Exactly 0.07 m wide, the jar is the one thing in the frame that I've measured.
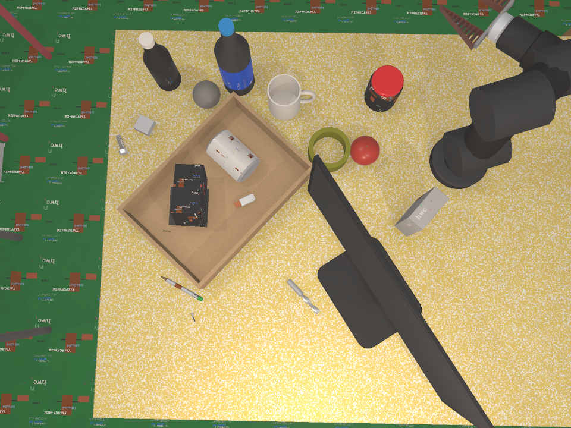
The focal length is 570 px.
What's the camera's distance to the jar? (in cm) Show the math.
Physical span = 7.0 cm (as stated)
Edge pixels: (369, 81), (398, 95)
Span in the image = sqrt((398 - 369)**2 + (95 - 81)**2) = 32 px
Distance = focal length * physical span / span in the image = 570 * 7.0 / 32 = 124.7 cm
